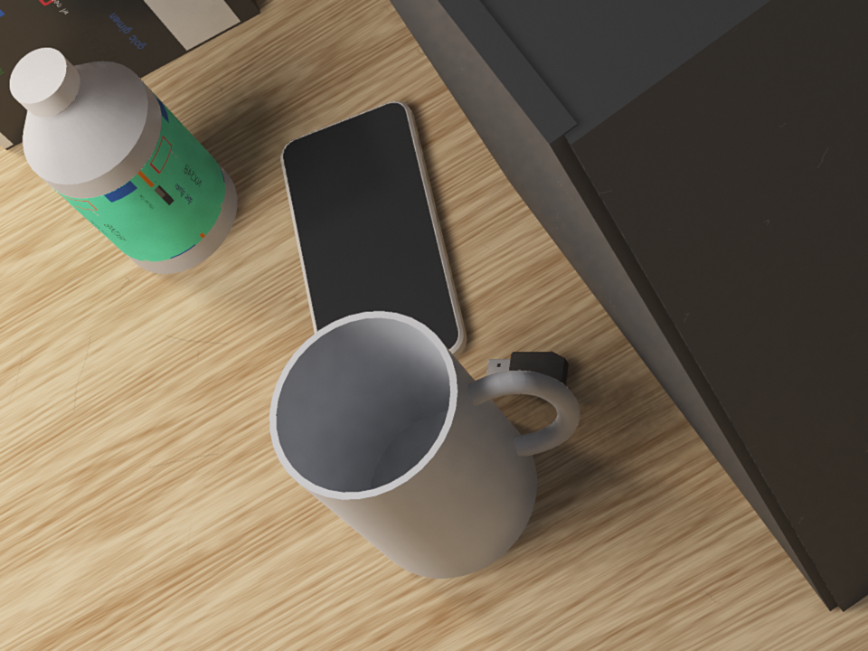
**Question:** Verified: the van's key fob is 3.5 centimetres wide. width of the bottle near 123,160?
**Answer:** 6.7 centimetres

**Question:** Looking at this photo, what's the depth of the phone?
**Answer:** 97.2 centimetres

